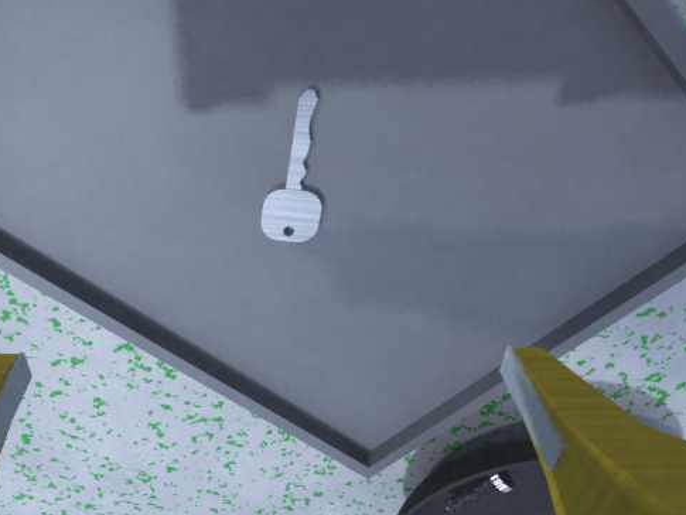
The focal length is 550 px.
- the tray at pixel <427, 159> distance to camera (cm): 19.1
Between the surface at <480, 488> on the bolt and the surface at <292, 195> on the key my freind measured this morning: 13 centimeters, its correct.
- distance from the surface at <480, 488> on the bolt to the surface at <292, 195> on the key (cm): 13
